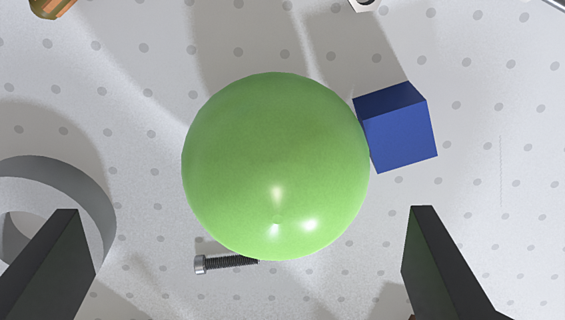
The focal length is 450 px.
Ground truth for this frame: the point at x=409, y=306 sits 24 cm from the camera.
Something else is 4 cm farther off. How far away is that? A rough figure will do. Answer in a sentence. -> It works out to 28 cm.
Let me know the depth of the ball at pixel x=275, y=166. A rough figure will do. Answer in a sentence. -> The ball at pixel x=275, y=166 is at a depth of 13 cm.
